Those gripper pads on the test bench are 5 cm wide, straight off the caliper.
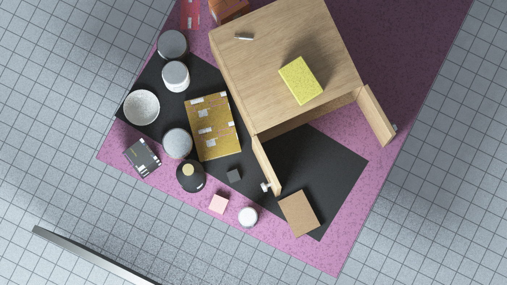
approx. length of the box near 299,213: 11 cm
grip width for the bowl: 10 cm
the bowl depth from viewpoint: 427 cm
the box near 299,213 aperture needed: 8 cm
